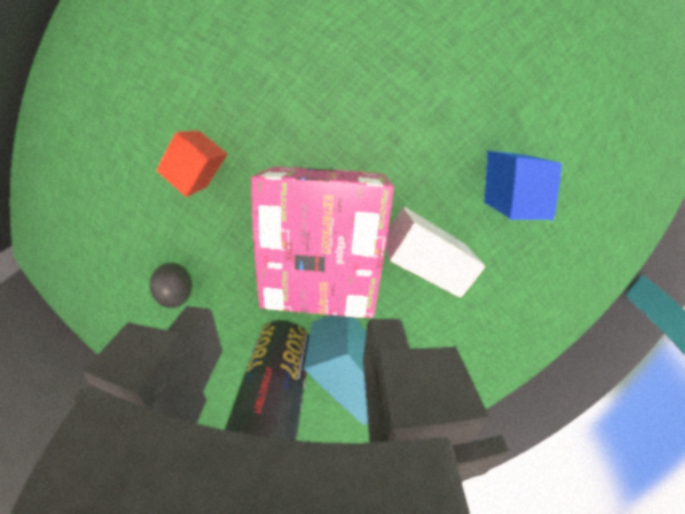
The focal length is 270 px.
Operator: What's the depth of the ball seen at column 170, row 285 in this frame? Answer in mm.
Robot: 193 millimetres
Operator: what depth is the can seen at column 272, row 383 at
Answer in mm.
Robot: 177 millimetres
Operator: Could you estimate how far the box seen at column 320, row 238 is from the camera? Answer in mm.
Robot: 160 millimetres
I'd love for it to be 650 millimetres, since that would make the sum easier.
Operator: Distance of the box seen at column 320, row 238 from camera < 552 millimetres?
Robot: yes
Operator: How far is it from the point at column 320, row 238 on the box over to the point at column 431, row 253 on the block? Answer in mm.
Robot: 73 millimetres
